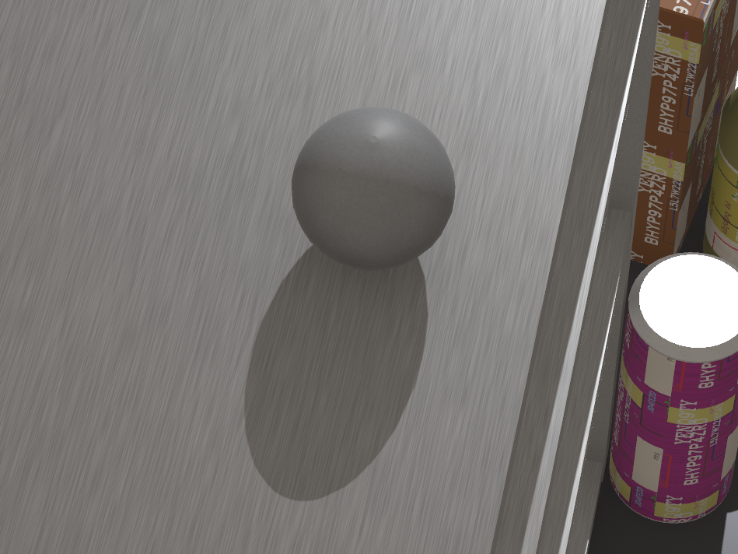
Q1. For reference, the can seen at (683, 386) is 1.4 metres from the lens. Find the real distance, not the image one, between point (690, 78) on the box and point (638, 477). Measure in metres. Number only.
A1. 0.174

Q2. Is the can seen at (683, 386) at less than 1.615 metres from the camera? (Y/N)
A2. Y.

